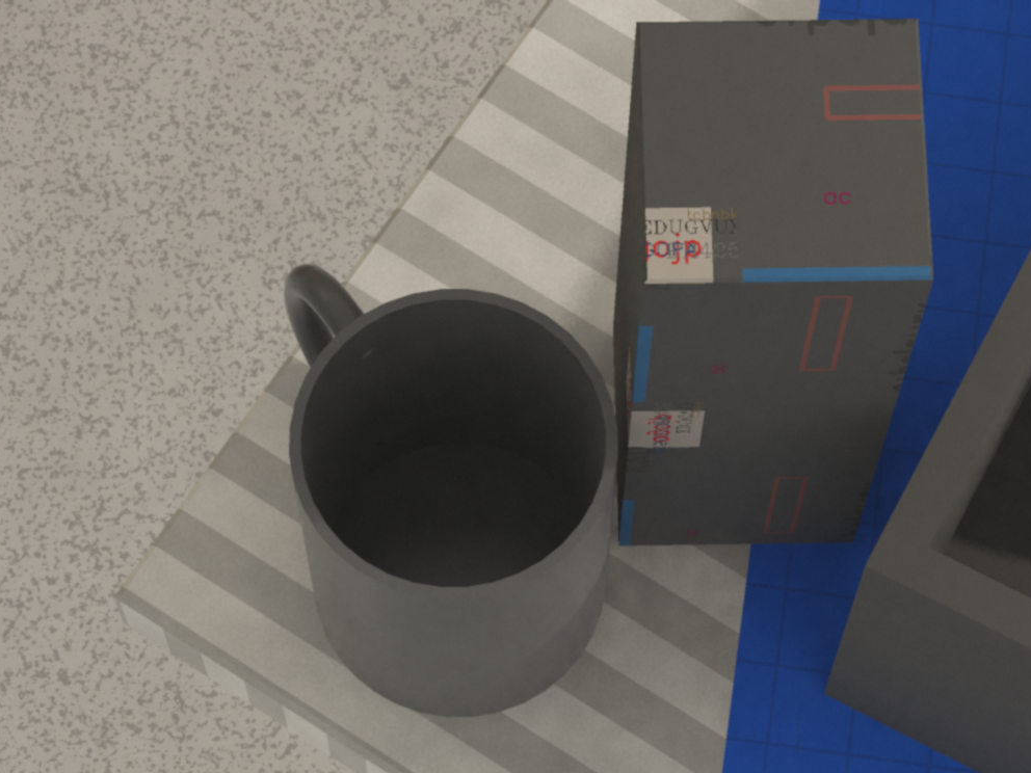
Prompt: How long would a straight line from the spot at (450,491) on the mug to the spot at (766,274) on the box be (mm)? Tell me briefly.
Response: Around 211 mm, point to point.

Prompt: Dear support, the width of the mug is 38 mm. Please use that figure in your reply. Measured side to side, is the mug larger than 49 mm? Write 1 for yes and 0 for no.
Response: 0

